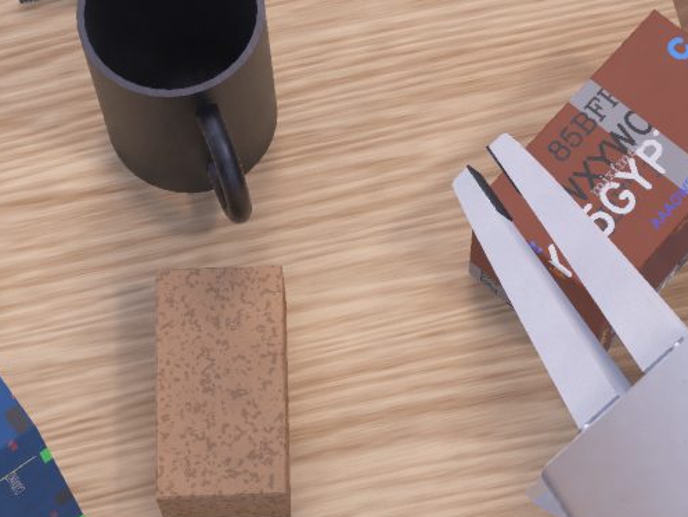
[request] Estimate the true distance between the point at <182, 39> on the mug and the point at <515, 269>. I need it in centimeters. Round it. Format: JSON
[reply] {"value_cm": 34}
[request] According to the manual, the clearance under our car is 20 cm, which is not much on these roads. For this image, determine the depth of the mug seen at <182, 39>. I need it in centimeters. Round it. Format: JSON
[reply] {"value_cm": 96}
